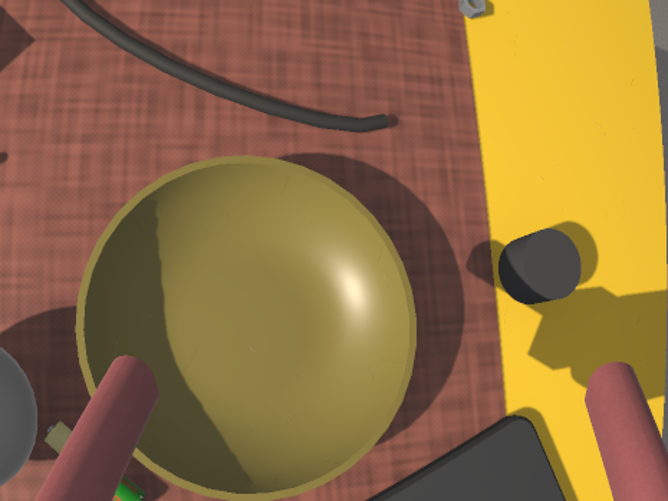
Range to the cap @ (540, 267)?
Roughly 27.1 cm.
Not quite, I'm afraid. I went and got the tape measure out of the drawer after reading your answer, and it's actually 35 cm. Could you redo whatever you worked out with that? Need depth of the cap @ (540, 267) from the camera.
Based on your figure, 35 cm.
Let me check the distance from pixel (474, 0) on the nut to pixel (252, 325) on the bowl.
Straight line: 27.1 cm.
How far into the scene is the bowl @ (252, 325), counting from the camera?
Depth: 32.1 cm.
